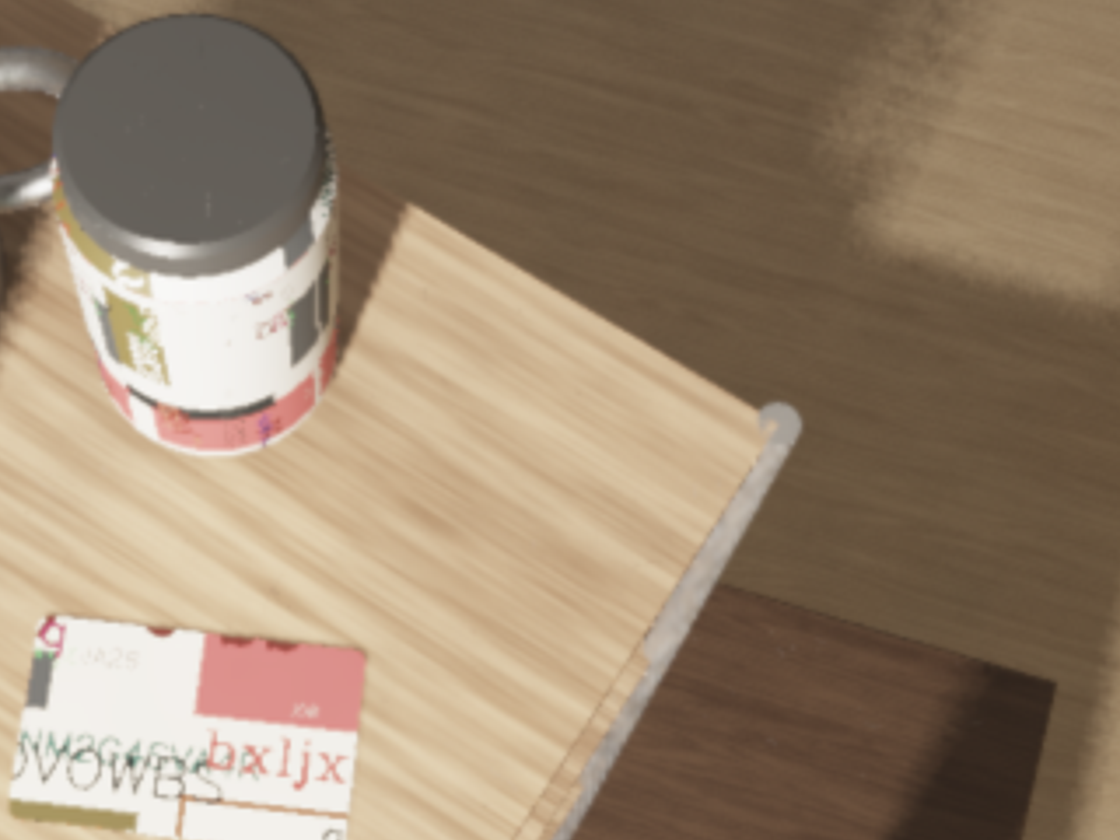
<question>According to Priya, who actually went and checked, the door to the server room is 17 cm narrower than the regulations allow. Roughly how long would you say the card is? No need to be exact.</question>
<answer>About 8 cm</answer>
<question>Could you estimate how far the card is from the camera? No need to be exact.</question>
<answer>About 56 cm</answer>
